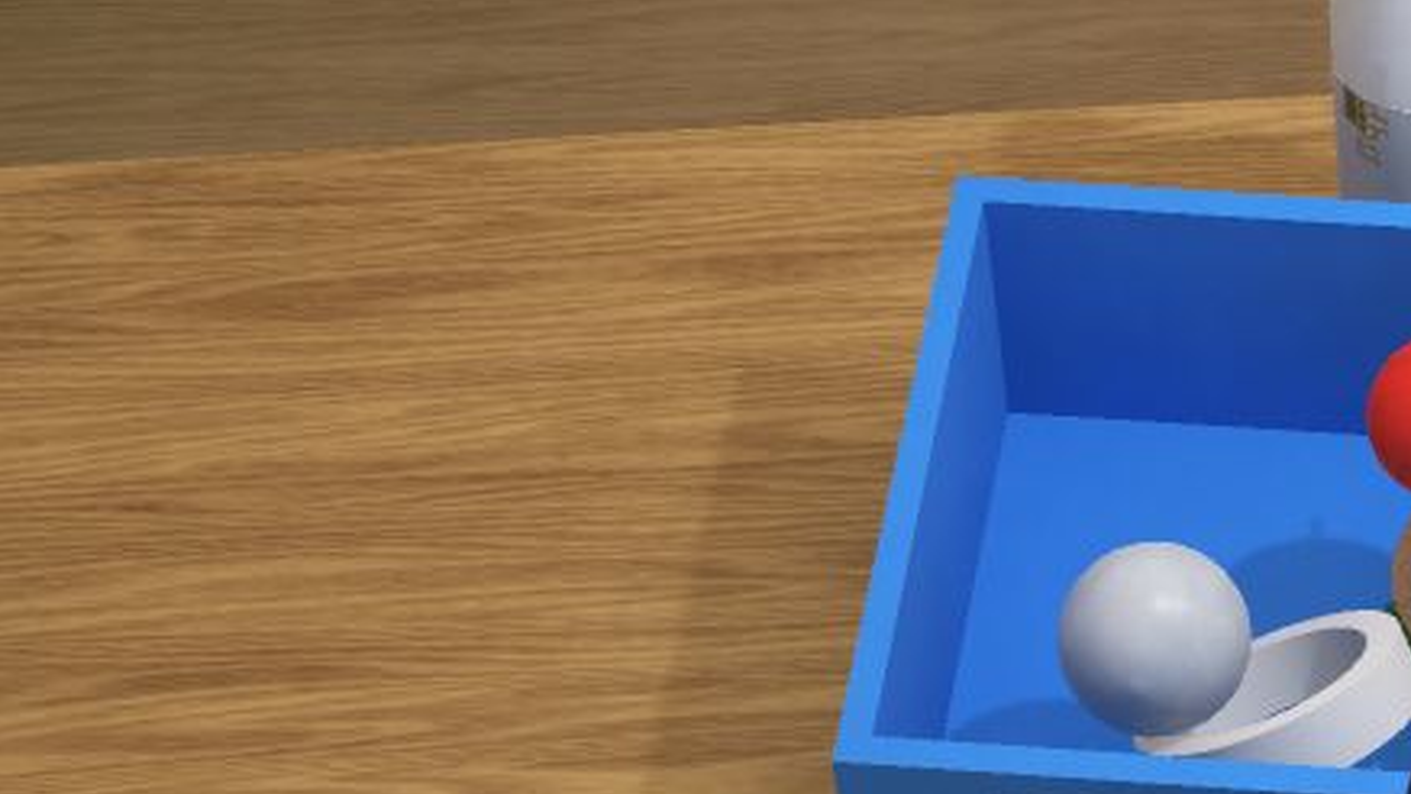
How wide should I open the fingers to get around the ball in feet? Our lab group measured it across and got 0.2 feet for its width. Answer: 0.2 feet
